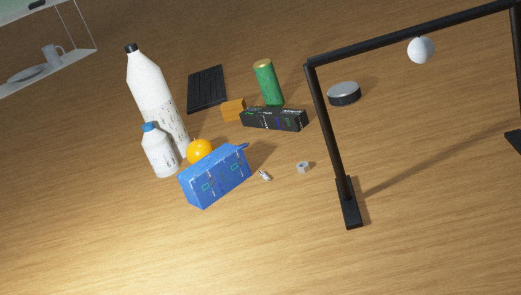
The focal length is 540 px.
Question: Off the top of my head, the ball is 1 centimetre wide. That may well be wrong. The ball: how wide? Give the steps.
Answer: Depth ≈ 85.8 cm
Opposite edges: (411, 59), (430, 40)
Size in the image = √((430 − 411)² + (59 − 40)²) = 27 px
Real size = depth × size in the image ÷ focal length = 85.8 × 27 ÷ 540 = 4.3 cm
